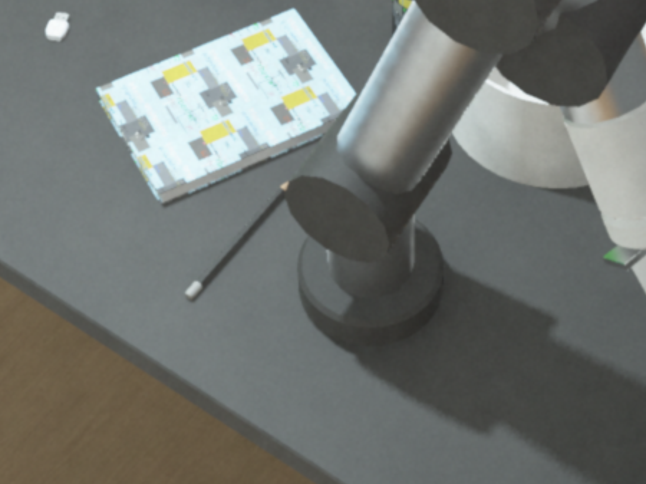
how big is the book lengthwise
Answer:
0.2 metres.
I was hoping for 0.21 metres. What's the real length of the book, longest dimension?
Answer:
0.2 metres.
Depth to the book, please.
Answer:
1.56 metres.
